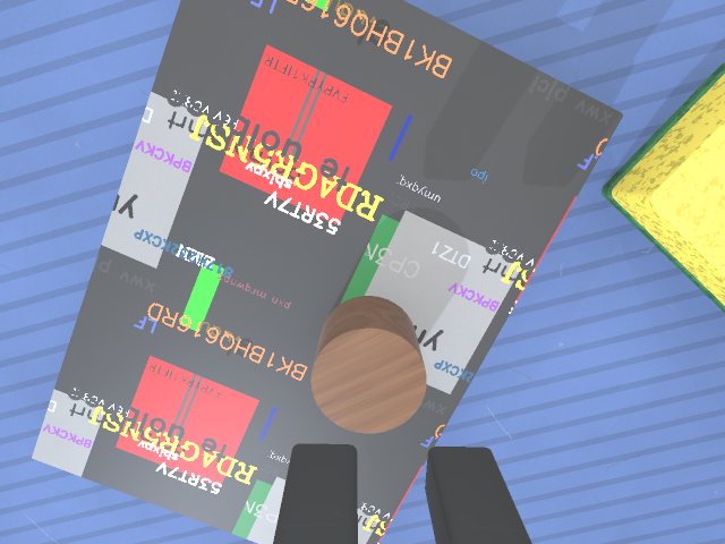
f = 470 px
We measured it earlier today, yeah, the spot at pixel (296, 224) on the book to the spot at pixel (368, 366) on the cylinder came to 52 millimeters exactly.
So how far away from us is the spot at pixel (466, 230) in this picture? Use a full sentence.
The distance from the camera to the spot at pixel (466, 230) is 153 millimeters.
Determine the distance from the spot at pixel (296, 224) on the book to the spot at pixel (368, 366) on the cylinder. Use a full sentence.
In the real scene, the spot at pixel (296, 224) on the book and the spot at pixel (368, 366) on the cylinder are separated by 52 millimeters, point to point.
